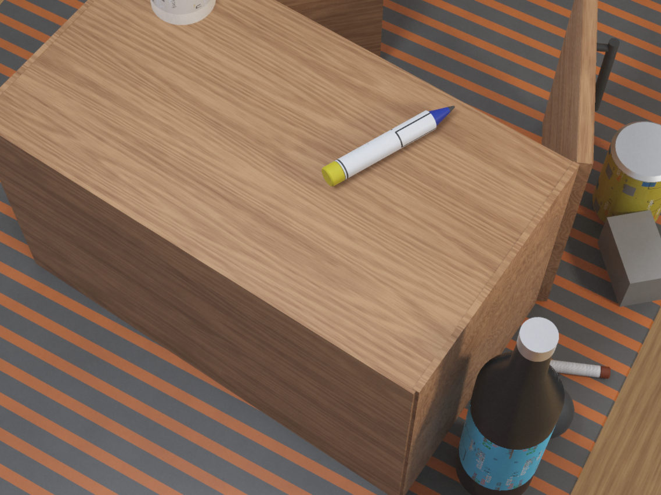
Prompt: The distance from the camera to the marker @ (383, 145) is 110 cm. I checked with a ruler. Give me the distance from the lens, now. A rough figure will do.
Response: 110 cm

